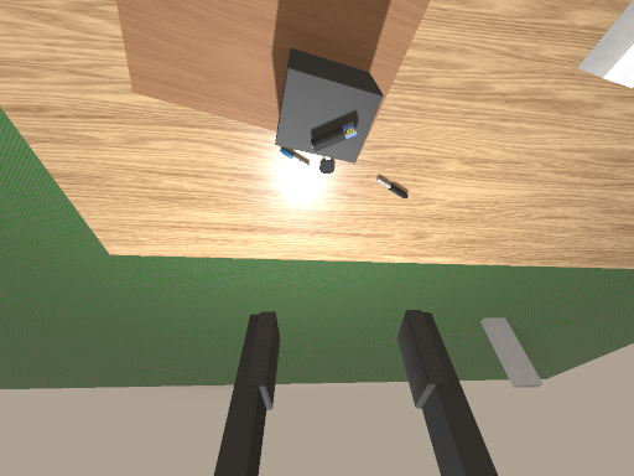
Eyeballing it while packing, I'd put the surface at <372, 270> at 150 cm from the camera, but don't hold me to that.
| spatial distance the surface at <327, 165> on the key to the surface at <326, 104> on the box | 14 cm |
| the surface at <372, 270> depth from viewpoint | 203 cm |
